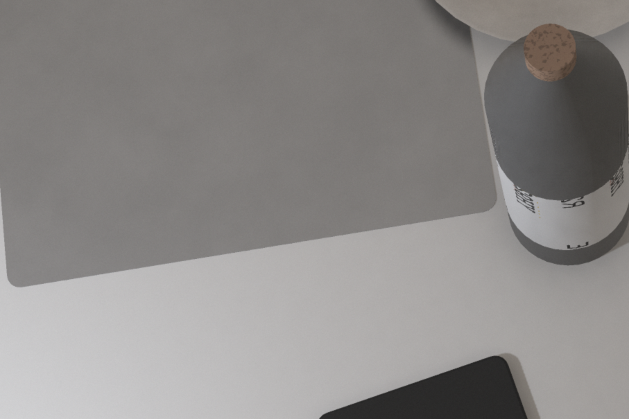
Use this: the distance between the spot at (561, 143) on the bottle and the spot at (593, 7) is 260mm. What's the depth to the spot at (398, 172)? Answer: approx. 1316mm
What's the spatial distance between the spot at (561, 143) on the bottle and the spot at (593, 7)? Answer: 260mm
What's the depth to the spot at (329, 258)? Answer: approx. 1307mm
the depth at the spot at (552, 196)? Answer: approx. 1149mm
